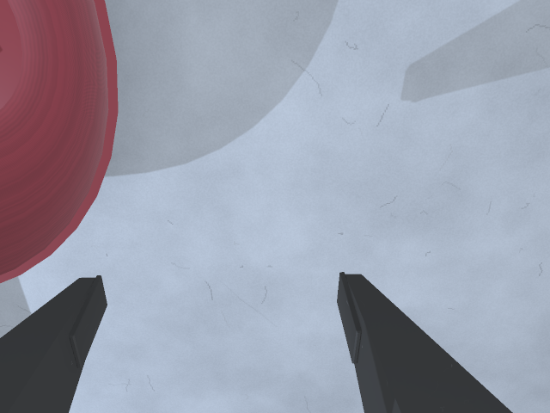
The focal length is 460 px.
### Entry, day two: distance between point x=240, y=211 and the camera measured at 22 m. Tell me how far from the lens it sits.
22 m can't be right. It looks like about 22 centimeters.

